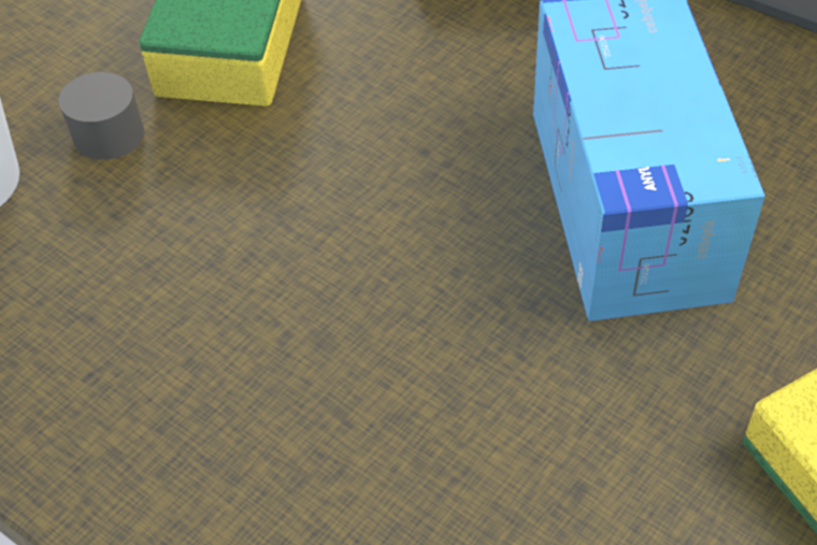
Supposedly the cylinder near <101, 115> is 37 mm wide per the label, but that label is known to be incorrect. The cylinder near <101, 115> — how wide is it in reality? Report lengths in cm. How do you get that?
Distance from the camera ≈ 55.7 cm
Edges: (67, 127), (136, 104)
Size in pixels = sqrt((136 - 67)^2 + (127 - 104)^2) = 73 px
Focal length ≈ 1190 px
Physical size = distance from the camera * size in pixels / focal length = 55.7 * 73 / 1190 = 3.4 cm
